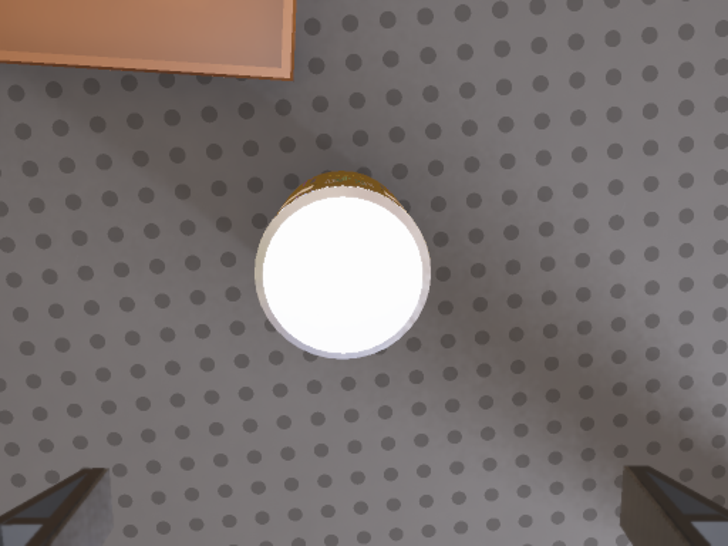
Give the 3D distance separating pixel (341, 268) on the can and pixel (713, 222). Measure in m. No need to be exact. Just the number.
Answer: 0.24
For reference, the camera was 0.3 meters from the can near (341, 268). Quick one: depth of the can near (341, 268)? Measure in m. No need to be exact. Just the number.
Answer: 0.3
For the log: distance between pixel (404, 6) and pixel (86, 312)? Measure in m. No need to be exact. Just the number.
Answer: 0.25
